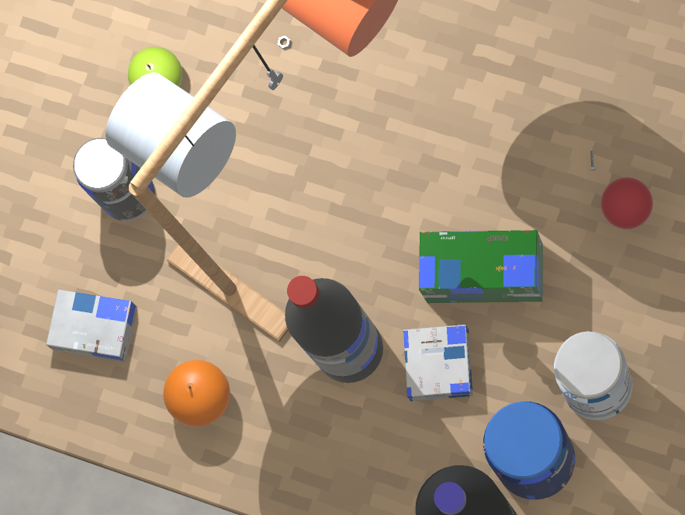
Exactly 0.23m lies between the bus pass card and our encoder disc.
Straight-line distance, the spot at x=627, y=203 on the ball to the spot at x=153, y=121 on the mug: 0.56m.
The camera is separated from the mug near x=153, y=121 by 2.89m.
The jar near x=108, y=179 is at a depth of 3.16m.
